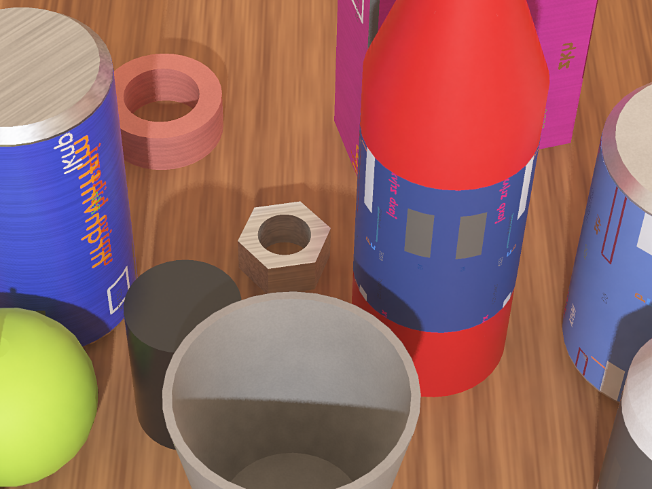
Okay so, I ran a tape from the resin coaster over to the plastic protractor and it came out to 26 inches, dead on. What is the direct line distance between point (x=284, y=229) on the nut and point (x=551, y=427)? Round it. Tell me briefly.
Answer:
The distance is about 5 inches.
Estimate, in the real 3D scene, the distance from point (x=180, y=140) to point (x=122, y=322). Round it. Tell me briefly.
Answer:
My estimate is 3 inches.
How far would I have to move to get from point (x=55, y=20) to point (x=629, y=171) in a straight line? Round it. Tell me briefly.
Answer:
~8 inches
